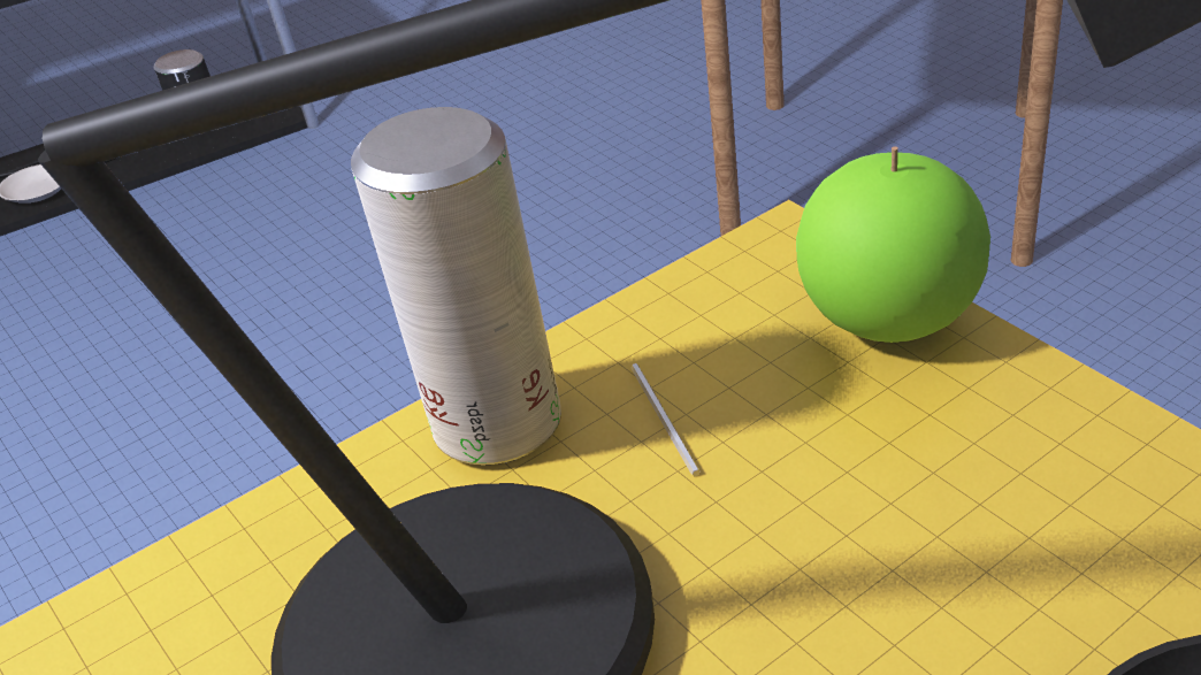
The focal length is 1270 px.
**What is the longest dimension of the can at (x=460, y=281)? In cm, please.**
13.7

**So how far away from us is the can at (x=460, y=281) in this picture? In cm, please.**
44.3

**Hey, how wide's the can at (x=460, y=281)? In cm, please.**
5.1

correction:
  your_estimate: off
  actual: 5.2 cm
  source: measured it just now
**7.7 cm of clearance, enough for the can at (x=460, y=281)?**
Yes

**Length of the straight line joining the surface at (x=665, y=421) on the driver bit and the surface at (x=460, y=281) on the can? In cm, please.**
11.3

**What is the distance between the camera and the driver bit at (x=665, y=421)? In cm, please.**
52.8

